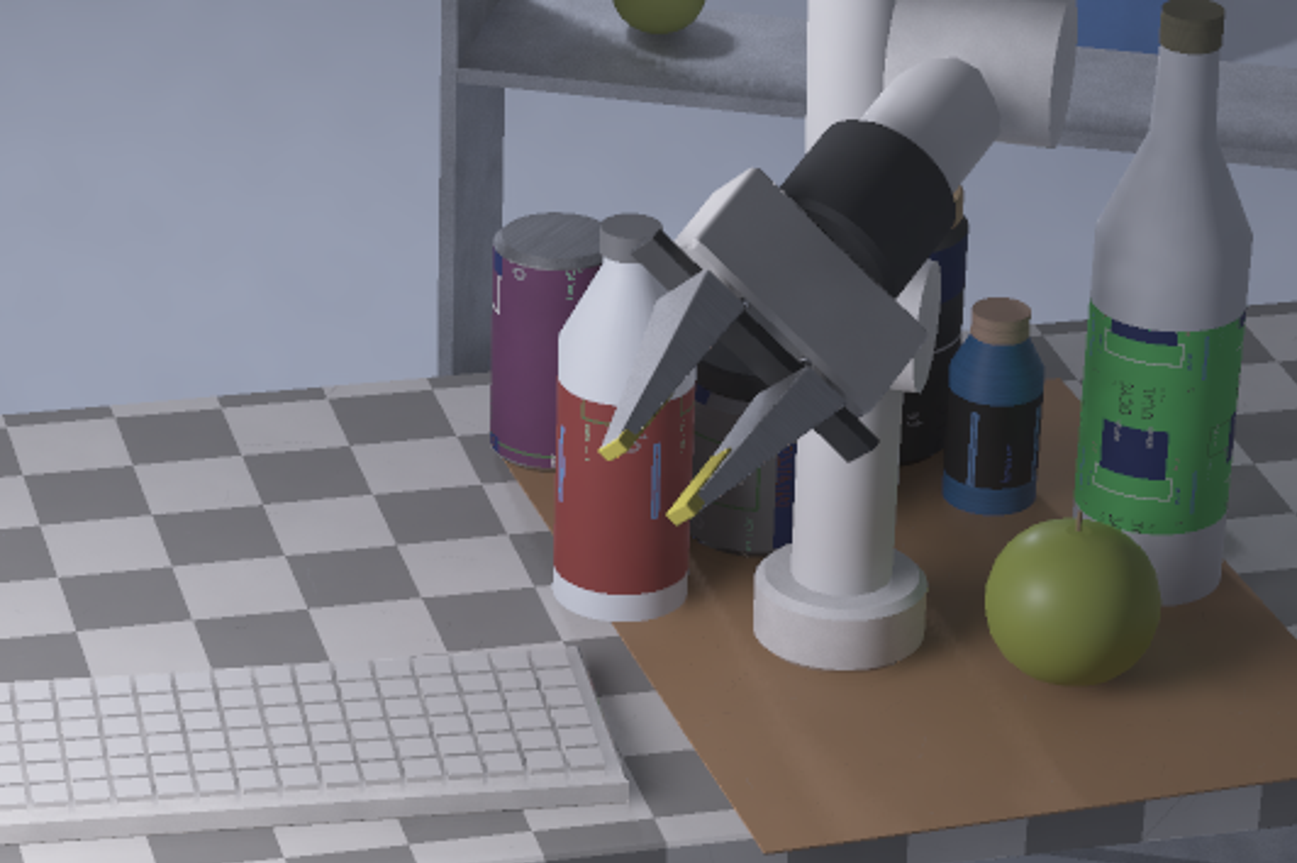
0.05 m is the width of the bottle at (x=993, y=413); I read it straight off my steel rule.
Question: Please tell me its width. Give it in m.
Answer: 0.05 m

